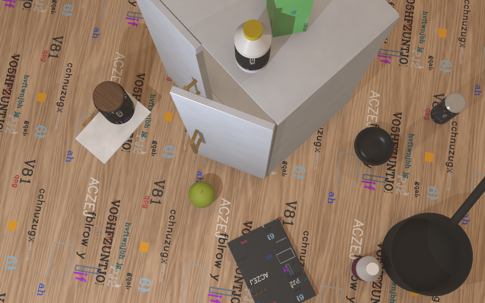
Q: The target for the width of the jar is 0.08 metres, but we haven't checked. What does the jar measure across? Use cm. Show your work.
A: Distance from the camera: about 148.3 cm
Endpoints: (102, 114), (125, 91)
Apparent span = sqrt((125 - 102)^2 + (114 - 91)^2) = 33 px
Focal length: about 620 px
True span = distance from the camera * apparent span / focal length = 148.3 * 33 / 620 = 7.9 cm
